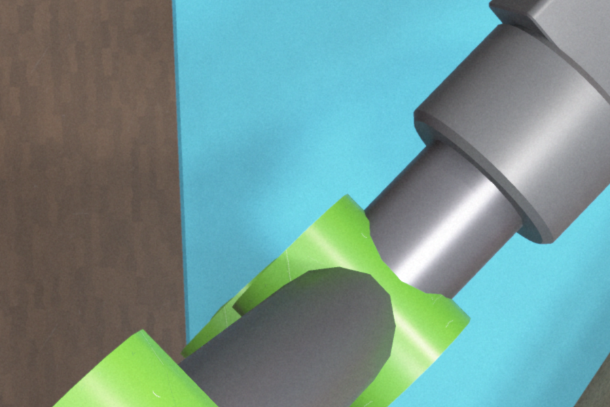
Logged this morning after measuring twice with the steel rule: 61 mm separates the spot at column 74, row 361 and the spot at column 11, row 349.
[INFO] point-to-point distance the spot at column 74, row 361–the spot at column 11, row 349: 61 mm
